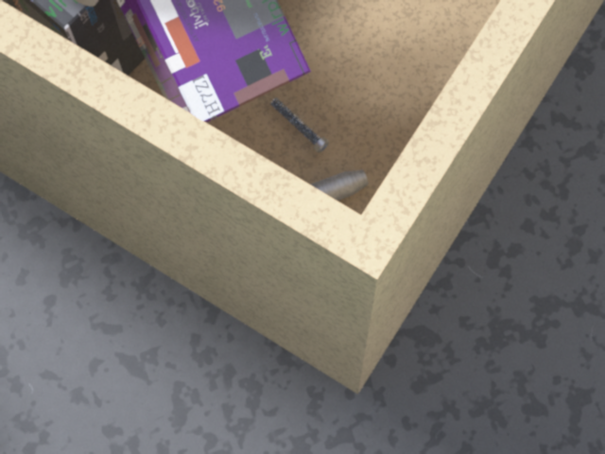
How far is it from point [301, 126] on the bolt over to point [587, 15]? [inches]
~5 inches
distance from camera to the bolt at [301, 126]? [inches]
~21 inches
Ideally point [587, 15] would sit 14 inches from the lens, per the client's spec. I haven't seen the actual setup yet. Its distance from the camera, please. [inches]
~20 inches
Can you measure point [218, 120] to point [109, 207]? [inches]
~3 inches
